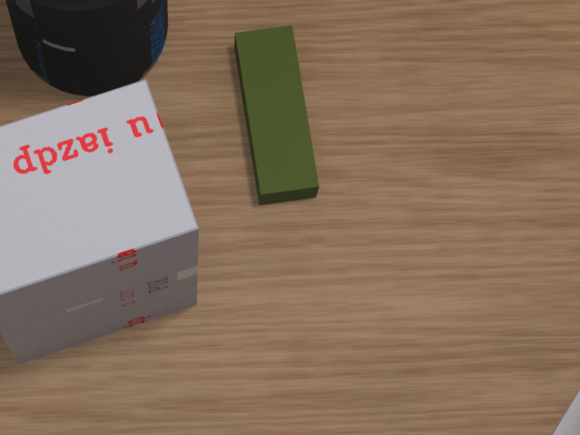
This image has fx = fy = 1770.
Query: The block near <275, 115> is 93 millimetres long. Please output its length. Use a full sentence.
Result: Along its longest axis, the block near <275, 115> measures 93 millimetres.
